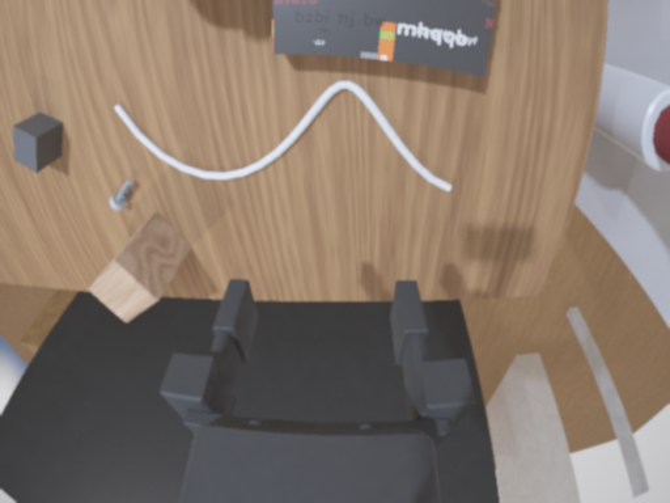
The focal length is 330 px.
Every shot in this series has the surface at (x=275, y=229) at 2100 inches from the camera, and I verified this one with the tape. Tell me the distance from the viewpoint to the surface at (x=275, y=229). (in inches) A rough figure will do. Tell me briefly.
About 13 inches, going by the photo. Is 2100 inches a typo?

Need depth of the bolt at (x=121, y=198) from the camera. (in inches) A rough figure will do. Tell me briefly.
Roughly 12 inches.

